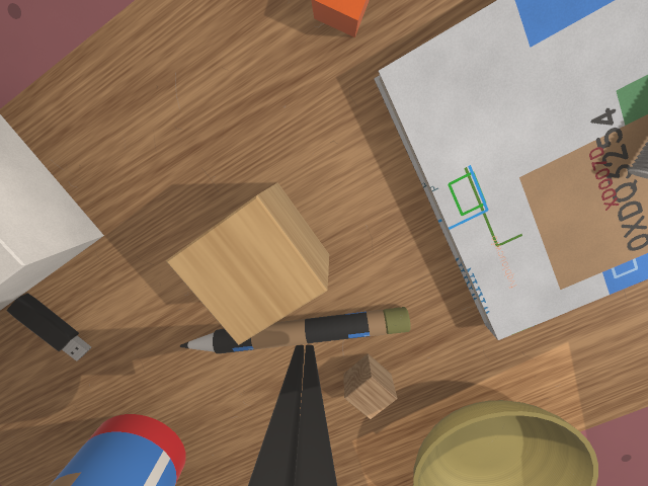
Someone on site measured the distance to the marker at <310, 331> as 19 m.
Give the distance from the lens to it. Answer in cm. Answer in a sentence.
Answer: Roughly 18.7cm. The 19 m figure must have the wrong number or unit.
